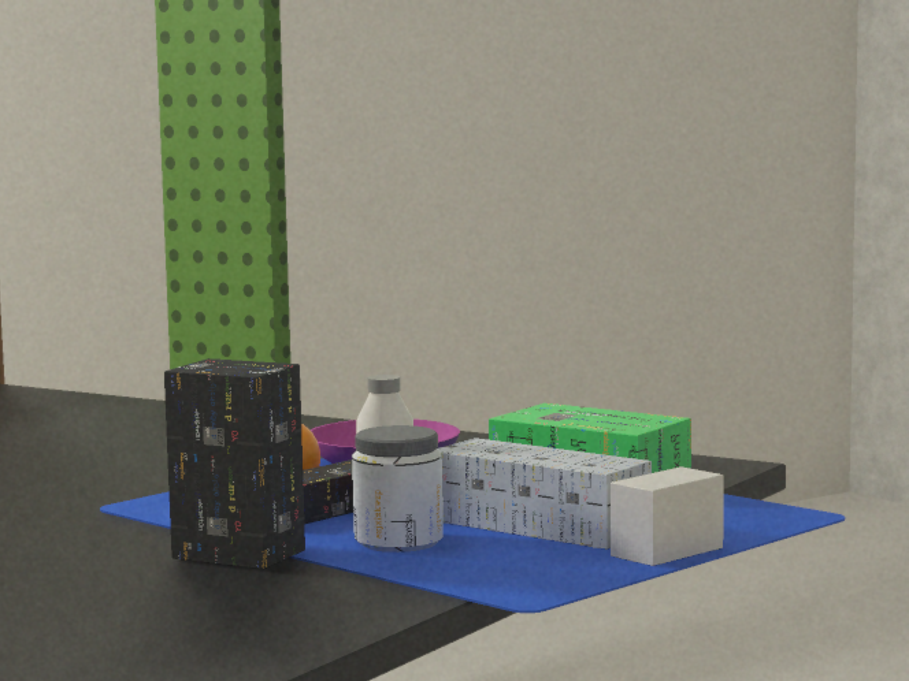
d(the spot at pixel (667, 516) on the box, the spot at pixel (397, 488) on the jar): 0.23 meters
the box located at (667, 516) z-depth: 1.88 meters
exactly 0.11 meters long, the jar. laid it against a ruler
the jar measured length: 0.11 meters
